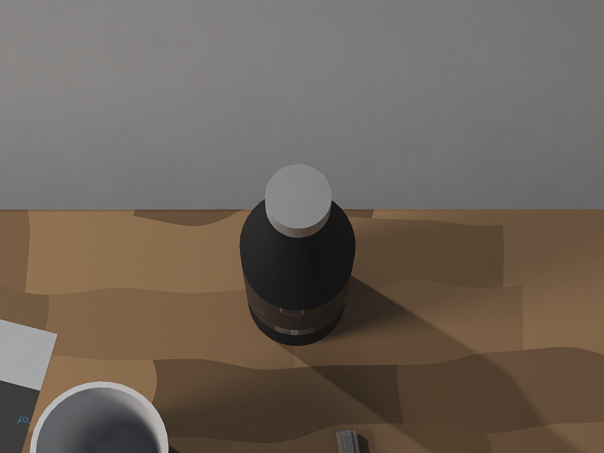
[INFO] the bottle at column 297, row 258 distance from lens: 0.654 metres
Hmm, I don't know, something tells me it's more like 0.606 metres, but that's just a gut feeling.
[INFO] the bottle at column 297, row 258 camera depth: 0.654 metres
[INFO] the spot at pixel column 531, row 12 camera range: 1.606 metres
